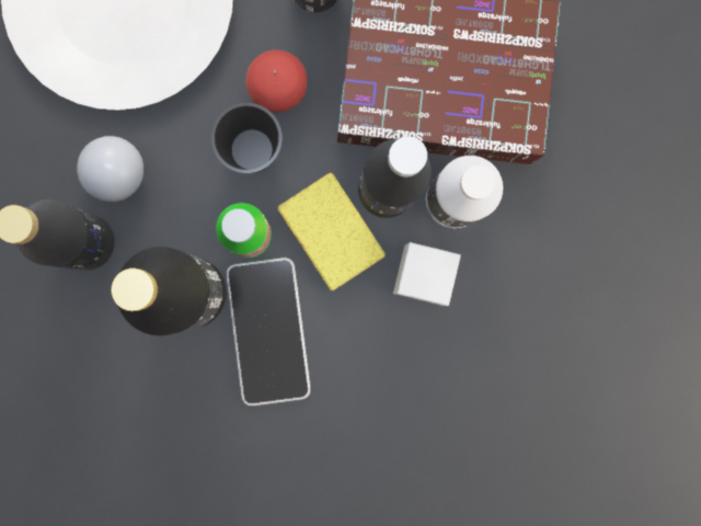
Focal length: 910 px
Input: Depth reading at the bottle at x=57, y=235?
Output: about 78.4 cm
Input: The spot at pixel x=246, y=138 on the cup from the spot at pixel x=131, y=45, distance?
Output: about 15.8 cm
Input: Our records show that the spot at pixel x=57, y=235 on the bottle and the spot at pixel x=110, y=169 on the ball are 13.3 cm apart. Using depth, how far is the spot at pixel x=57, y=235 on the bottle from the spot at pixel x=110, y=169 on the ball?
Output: 13.3 cm
